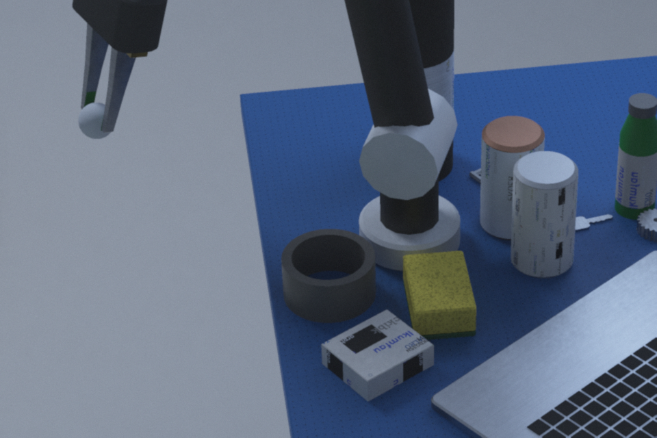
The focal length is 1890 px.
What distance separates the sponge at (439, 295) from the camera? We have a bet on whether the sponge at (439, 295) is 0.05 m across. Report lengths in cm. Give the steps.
Real size ~ 6.8 cm
Endpoints: (406, 298), (472, 292)
Size in the image = sqrt((472 - 406)**2 + (298 - 292)**2) = 66 px
Depth = focal length * real size / size in the image = 1890 * 6.8 / 66 = 194.7 cm
